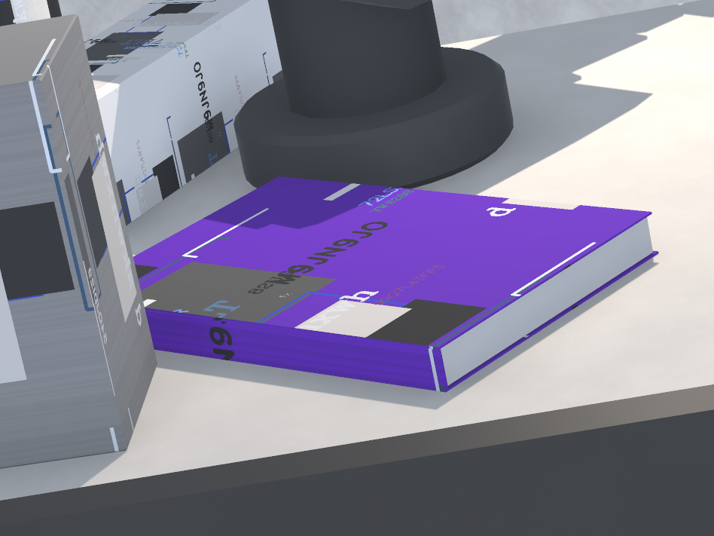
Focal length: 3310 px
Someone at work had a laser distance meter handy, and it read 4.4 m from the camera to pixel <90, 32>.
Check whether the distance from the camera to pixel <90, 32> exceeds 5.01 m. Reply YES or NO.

NO

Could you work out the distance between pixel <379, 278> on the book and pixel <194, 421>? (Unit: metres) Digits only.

0.1

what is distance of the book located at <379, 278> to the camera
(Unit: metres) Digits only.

1.23

